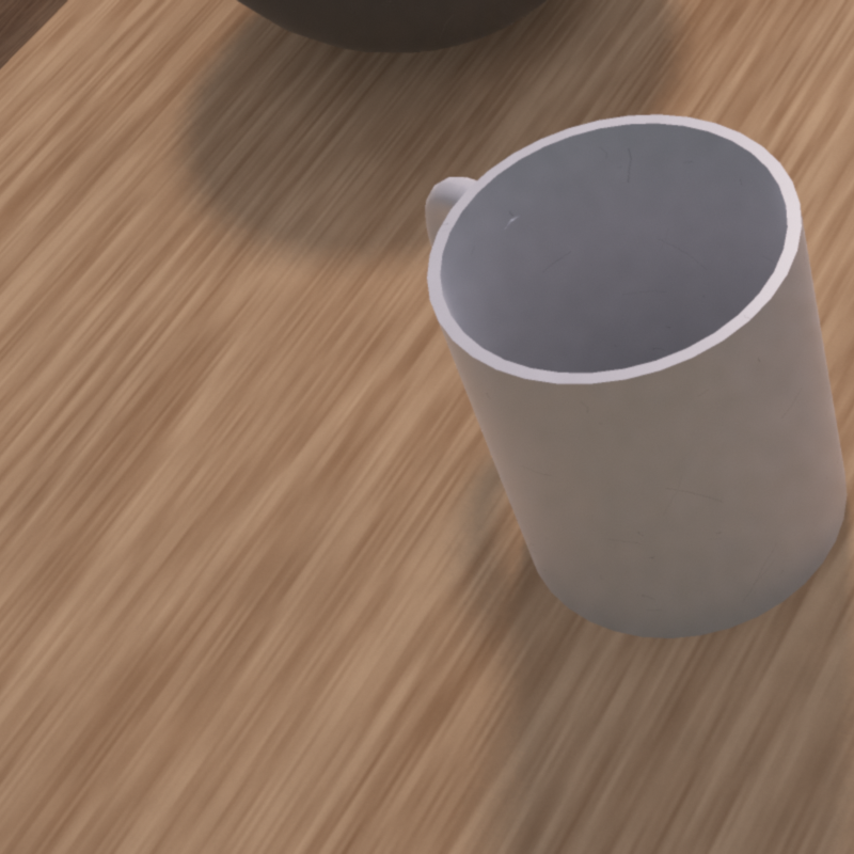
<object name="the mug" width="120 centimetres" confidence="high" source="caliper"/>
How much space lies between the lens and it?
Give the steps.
120 centimetres can't be right, so I'll go by the picture.
Actual span: about 8.0 cm
Edges: (486, 442), (816, 312)
Apparent span = sqrt((816 - 486)^2 + (442 - 312)^2) = 355 px
Focal length: about 1800 px
Distance from the camera = focal length * actual span / apparent span = 1800 * 8.0 / 355 = 40.6 cm
